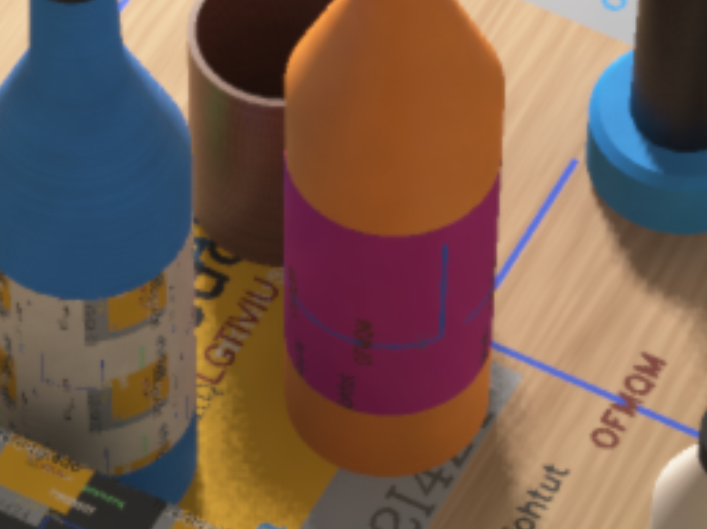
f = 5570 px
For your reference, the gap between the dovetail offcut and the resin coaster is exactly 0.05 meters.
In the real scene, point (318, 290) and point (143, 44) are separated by 0.23 meters, point to point.
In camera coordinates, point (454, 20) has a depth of 1.88 meters.
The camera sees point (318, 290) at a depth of 1.97 meters.
